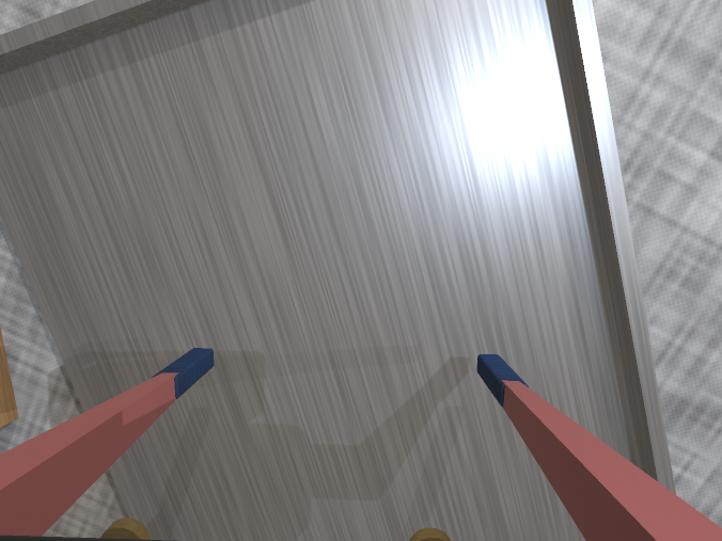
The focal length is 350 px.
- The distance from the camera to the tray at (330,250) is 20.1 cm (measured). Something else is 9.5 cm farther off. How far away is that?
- 29.6 cm
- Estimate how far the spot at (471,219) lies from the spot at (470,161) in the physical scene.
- Around 3.1 cm
